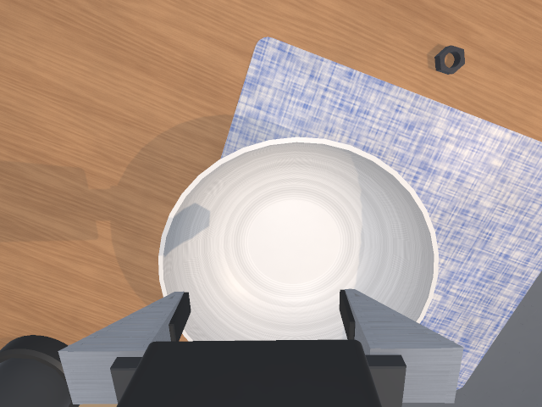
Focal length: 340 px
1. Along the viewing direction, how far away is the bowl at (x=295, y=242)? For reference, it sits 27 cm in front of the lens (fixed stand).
27 cm
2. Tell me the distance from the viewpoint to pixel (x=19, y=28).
23.2 cm
